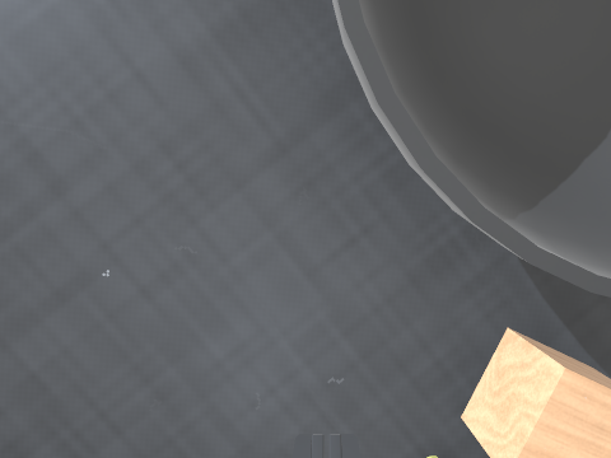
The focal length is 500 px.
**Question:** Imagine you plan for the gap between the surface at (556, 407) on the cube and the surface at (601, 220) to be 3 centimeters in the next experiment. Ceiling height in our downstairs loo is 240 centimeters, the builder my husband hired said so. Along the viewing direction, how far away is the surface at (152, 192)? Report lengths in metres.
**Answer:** Roughly 0.126 meters.

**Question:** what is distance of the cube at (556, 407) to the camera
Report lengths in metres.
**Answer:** Roughly 0.108 meters.

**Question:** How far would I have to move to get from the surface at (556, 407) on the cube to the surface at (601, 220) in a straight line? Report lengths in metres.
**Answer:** Roughly 0.043 meters.

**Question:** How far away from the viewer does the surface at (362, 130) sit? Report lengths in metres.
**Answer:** Roughly 0.127 meters.

